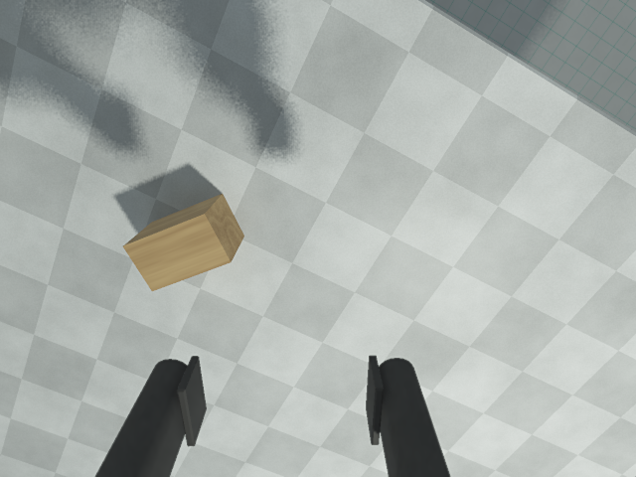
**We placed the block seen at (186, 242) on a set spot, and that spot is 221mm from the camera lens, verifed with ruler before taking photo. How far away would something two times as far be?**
442mm

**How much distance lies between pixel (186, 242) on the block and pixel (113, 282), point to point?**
96mm

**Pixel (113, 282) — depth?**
279mm

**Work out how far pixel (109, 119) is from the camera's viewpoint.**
235mm

